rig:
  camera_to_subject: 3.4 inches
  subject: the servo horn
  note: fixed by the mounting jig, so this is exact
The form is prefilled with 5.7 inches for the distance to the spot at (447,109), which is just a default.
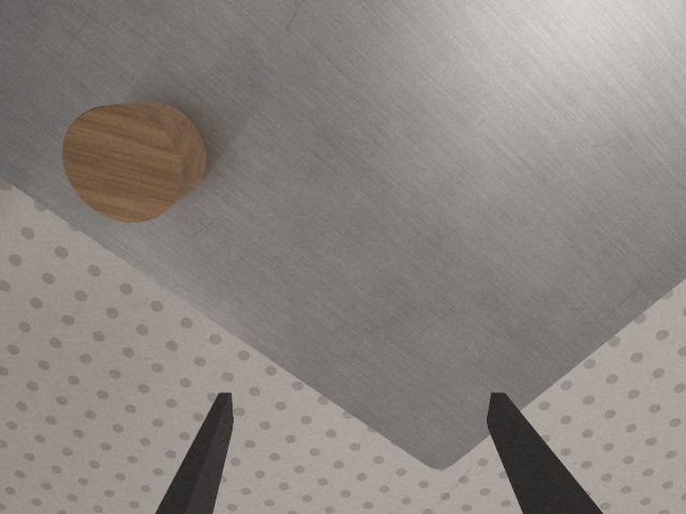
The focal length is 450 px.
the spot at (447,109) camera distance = 6.9 inches.
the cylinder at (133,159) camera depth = 6 inches.
